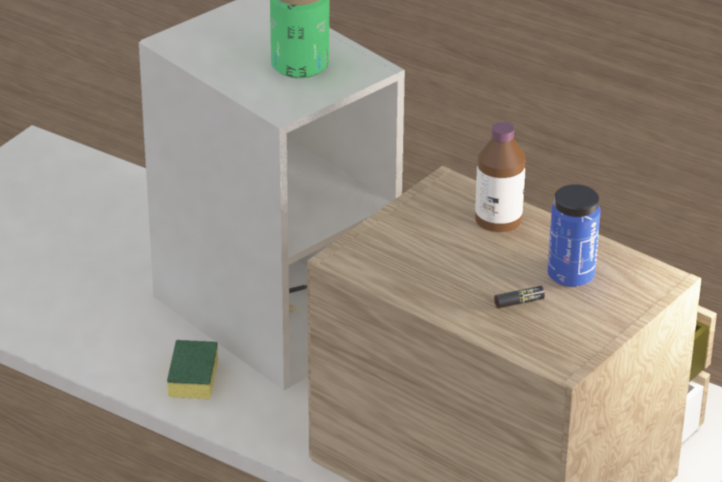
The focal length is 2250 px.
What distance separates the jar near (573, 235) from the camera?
2.93 meters
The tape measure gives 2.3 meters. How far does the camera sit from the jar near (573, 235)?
2.3 meters
